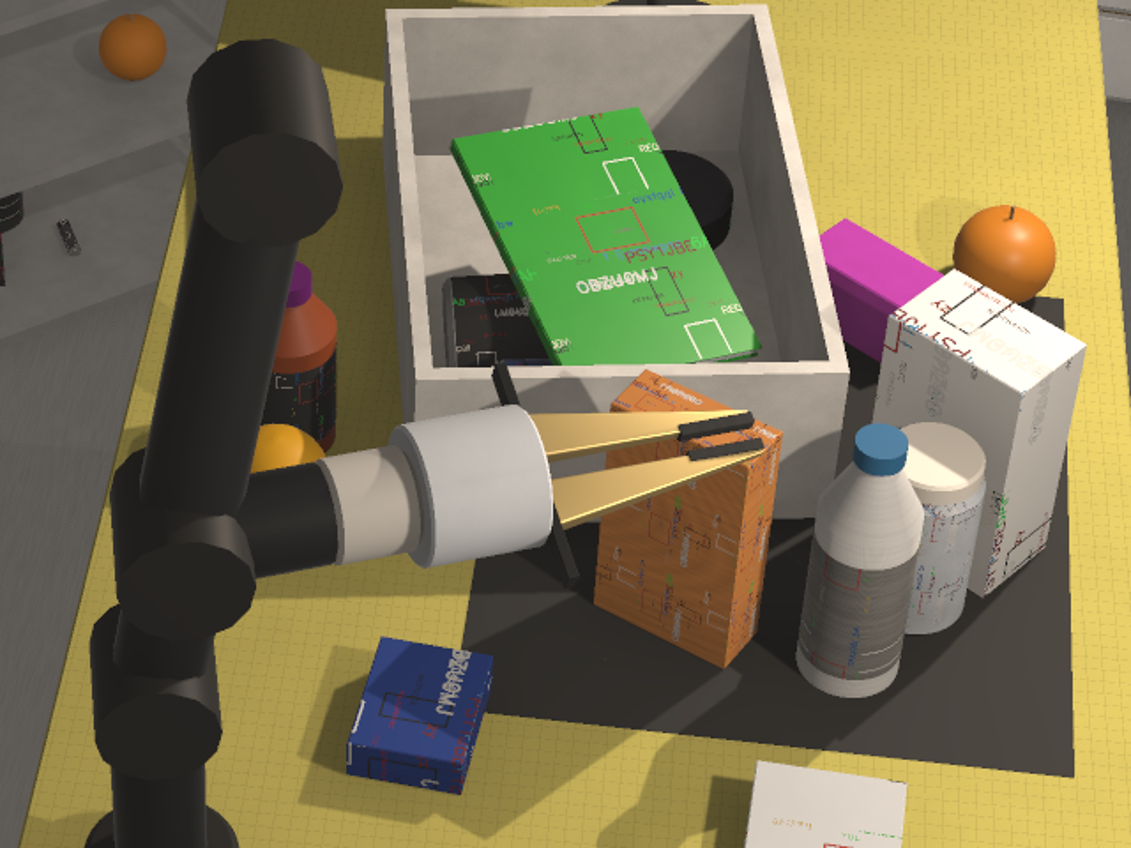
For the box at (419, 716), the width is 0.07 metres.
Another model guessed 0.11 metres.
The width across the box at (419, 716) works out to 0.07 metres.
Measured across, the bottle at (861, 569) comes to 0.06 metres.
